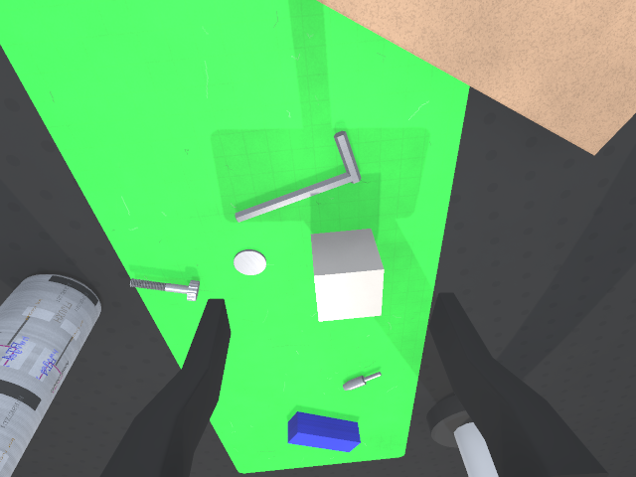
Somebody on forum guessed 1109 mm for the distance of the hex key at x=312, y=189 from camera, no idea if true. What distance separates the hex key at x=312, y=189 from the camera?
~207 mm
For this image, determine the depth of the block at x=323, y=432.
~371 mm
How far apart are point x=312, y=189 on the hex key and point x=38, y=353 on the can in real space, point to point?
~182 mm
